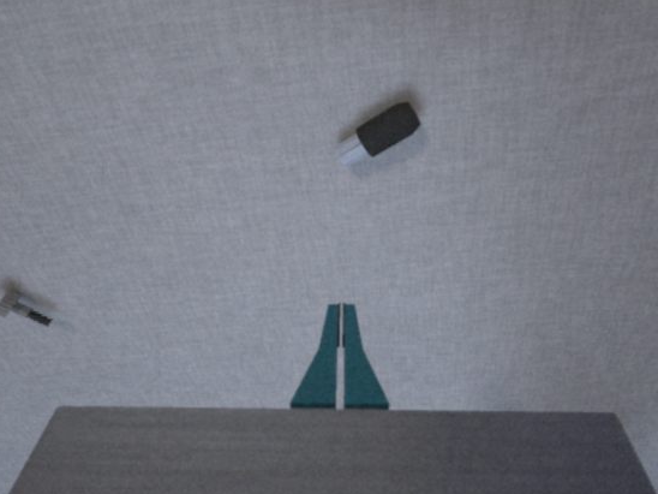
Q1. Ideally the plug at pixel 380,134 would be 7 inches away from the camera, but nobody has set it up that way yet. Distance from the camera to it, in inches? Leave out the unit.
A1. 9.4

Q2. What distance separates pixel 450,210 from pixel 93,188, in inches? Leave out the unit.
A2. 8.6

